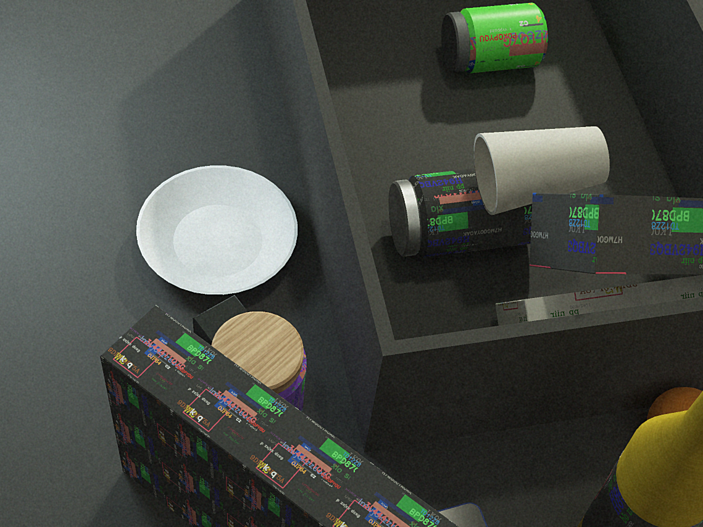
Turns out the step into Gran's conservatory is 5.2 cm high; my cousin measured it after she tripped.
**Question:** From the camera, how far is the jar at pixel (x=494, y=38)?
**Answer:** about 125.9 cm

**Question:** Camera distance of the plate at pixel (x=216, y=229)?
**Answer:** about 116.1 cm

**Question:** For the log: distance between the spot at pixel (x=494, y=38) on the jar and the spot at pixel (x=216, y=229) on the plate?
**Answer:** about 36.8 cm

